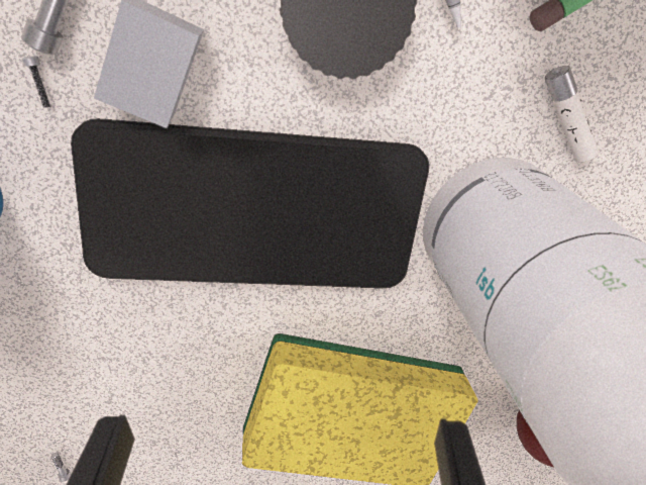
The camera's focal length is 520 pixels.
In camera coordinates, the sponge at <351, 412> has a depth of 26.9 cm.
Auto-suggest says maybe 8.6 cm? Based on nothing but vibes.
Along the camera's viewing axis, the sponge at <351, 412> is 26.9 cm out.
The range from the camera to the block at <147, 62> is 18.5 cm.
